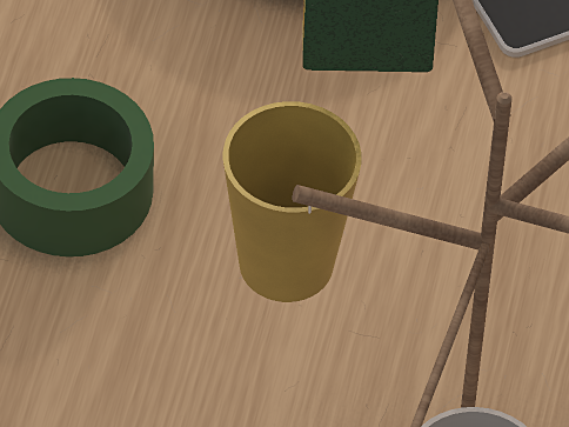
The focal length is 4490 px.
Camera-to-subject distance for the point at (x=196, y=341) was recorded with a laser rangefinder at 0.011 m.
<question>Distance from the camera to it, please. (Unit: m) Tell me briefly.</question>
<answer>That 0.011 m doesn't fit this picture. I'd estimate 2.74 m.</answer>
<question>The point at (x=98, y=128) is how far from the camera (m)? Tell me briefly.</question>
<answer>2.81 m from the camera.</answer>
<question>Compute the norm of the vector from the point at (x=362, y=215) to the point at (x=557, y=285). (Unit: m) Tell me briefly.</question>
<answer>I get 0.38 m.</answer>
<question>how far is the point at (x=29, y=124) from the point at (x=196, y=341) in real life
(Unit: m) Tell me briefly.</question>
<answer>Approximately 0.18 m.</answer>
